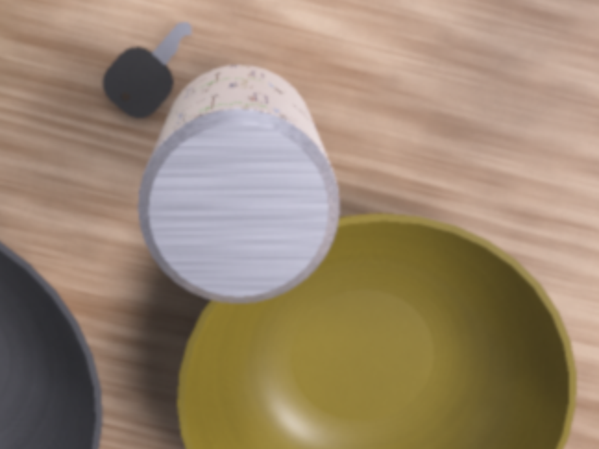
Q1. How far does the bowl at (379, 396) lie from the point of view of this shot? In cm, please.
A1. 45.3

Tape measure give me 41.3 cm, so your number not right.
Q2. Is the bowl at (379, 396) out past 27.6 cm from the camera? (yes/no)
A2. Yes

